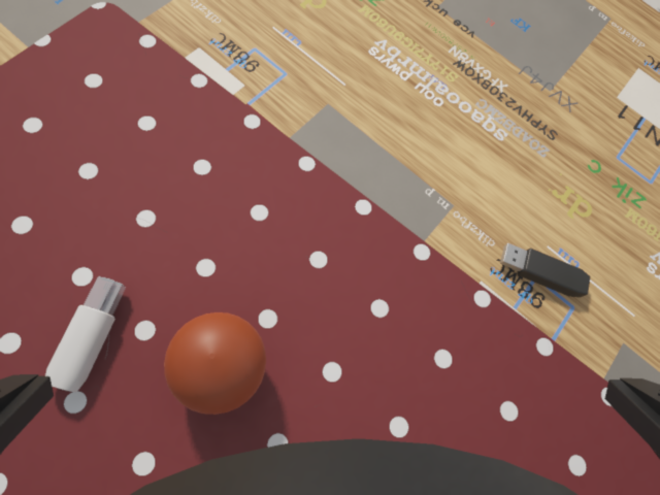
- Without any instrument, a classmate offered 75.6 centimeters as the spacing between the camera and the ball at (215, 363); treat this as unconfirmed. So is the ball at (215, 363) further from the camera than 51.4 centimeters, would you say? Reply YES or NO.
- NO
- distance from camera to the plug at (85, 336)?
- Approximately 20 centimeters
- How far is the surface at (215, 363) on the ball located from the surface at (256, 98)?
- Approximately 16.6 centimeters
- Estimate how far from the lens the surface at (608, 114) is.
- Approximately 31.2 centimeters
